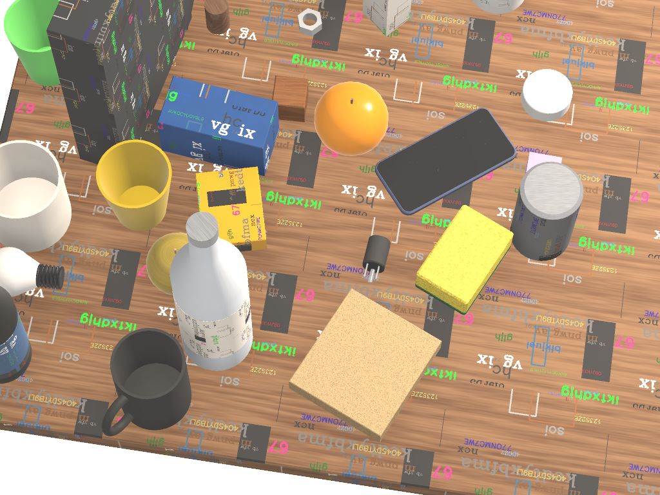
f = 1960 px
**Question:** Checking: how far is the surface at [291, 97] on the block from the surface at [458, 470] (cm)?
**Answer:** About 45 centimeters

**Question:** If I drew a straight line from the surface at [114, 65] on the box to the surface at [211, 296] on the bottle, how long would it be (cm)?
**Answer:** About 26 centimeters

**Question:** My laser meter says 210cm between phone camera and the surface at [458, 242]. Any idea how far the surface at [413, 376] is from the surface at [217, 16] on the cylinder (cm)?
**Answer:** About 47 centimeters

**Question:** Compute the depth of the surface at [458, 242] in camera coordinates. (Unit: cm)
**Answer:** 210 centimeters

